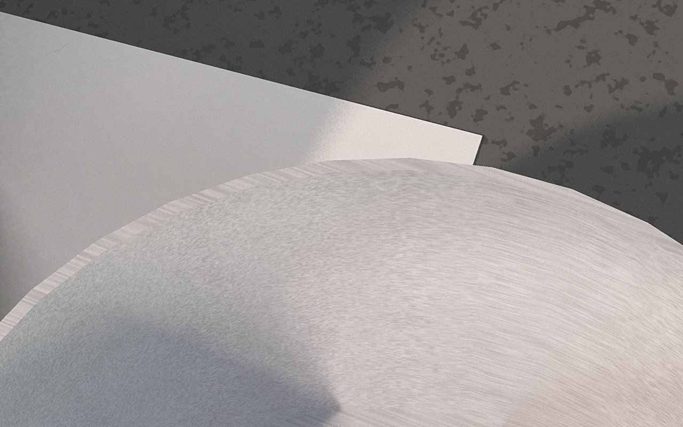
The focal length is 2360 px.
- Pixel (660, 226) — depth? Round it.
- Around 62 cm
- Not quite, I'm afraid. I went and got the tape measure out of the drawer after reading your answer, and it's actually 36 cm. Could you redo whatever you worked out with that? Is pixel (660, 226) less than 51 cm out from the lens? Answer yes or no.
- Yes
